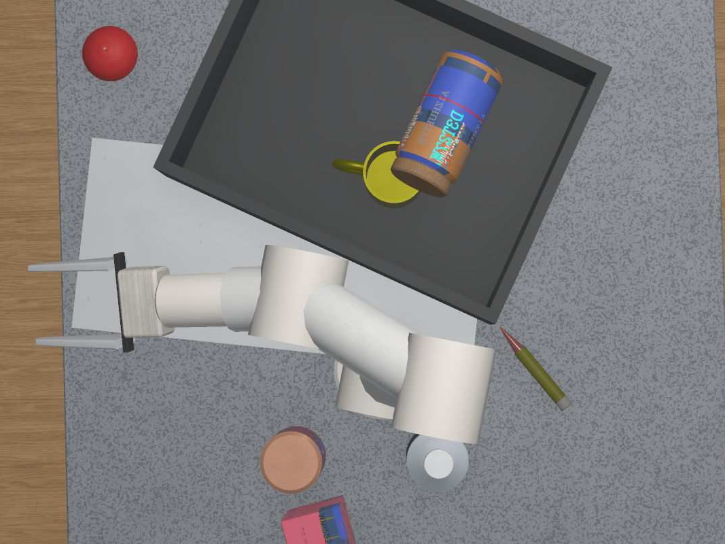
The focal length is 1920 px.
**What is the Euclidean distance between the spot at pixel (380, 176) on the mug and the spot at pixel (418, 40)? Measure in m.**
about 0.16 metres

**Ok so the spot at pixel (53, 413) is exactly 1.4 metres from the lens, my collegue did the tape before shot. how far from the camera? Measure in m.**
1.4 metres

